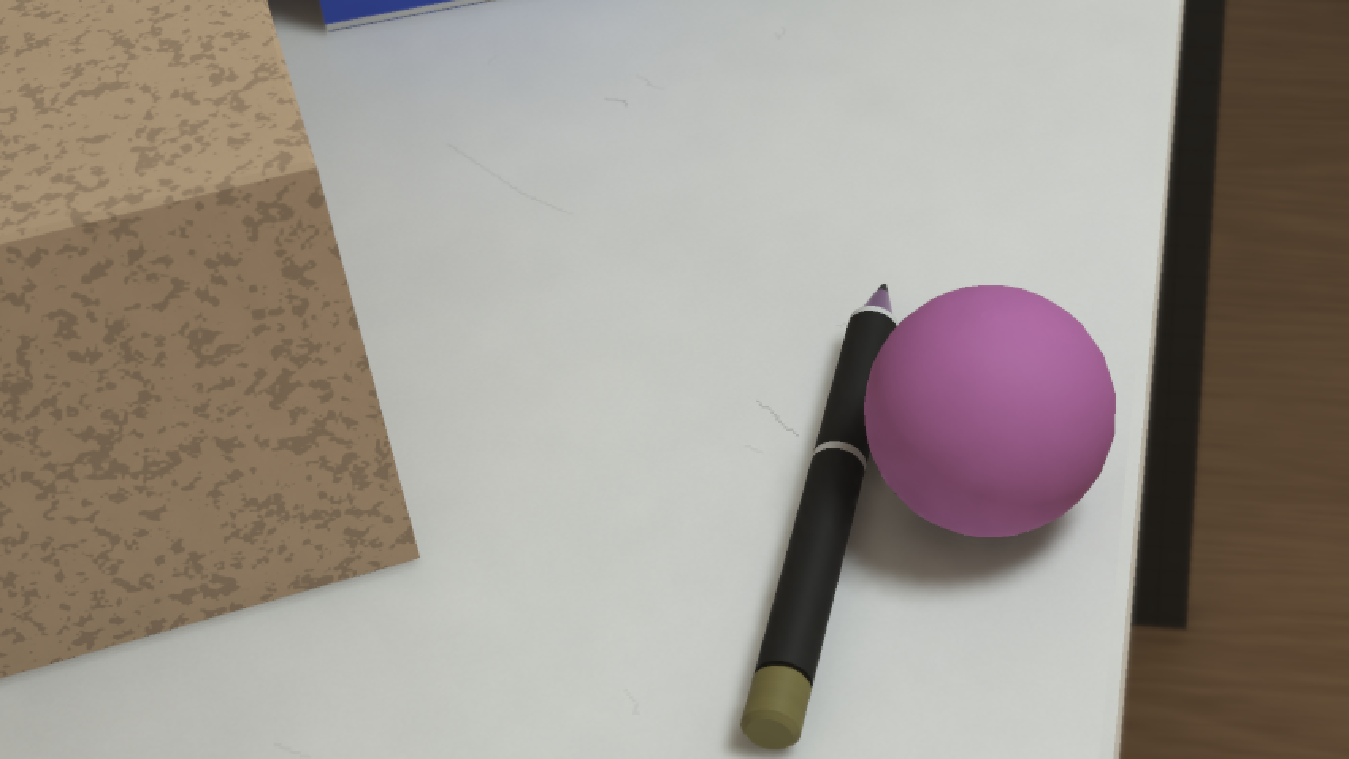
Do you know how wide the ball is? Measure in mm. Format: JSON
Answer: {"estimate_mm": 39}
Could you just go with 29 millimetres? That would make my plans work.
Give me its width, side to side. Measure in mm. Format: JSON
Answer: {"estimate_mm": 39}
